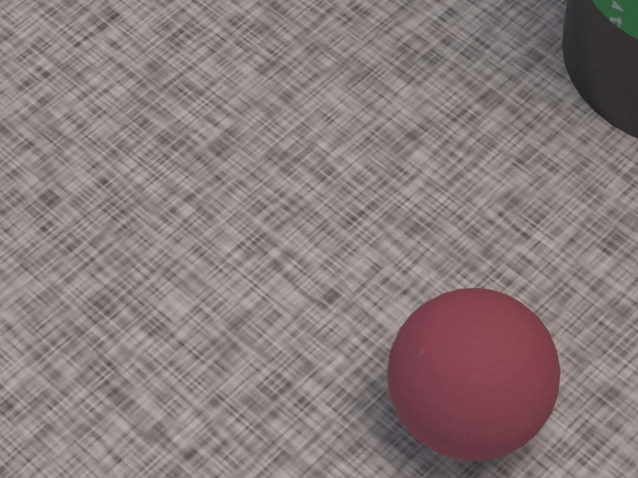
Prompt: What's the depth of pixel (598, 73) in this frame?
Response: 522 mm

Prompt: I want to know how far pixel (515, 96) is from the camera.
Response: 540 mm

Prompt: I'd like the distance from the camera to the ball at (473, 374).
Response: 441 mm

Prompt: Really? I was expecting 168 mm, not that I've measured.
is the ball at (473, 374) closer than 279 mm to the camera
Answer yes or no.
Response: no

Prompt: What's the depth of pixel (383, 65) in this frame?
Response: 547 mm

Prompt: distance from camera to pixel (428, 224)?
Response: 515 mm

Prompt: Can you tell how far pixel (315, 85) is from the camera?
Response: 543 mm

